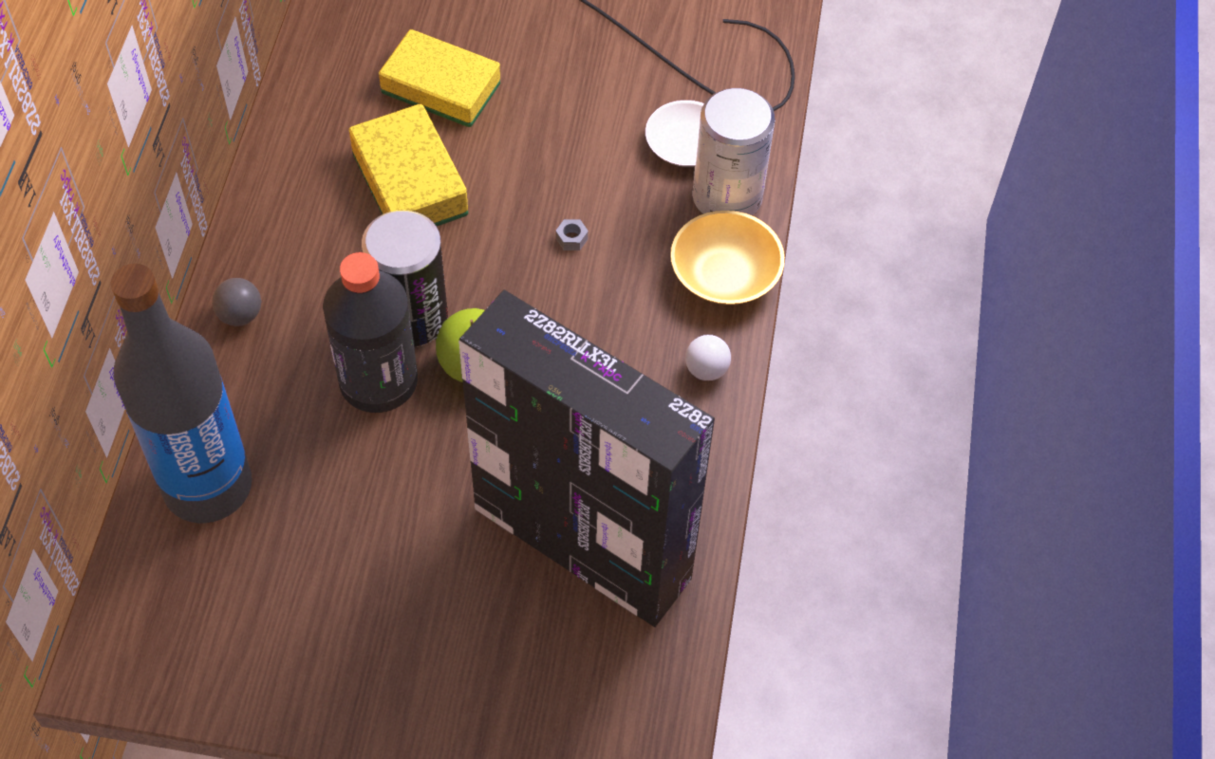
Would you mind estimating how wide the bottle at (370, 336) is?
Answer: Somewhere near 0.07 m.
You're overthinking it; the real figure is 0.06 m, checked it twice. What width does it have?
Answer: According to the information above, 0.06 m.
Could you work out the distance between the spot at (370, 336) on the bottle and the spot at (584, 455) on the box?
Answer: I get 0.22 m.
